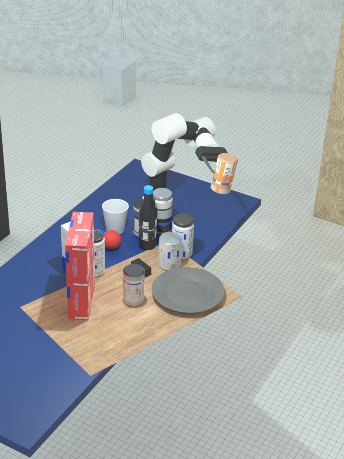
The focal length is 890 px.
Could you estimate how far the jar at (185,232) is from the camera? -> Close to 2.92 m.
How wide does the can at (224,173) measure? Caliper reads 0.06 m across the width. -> It's 0.06 m.
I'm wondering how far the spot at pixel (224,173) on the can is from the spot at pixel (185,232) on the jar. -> I get 0.22 m.
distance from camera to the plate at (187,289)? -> It's 2.69 m away.
